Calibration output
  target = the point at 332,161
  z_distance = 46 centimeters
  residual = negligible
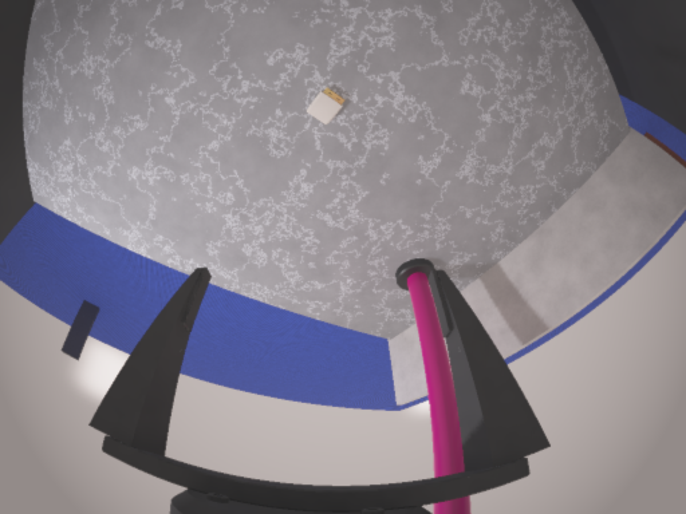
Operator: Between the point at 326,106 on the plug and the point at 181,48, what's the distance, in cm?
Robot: 27 centimeters
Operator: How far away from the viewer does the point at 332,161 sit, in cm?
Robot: According to the information above, 46 centimeters.
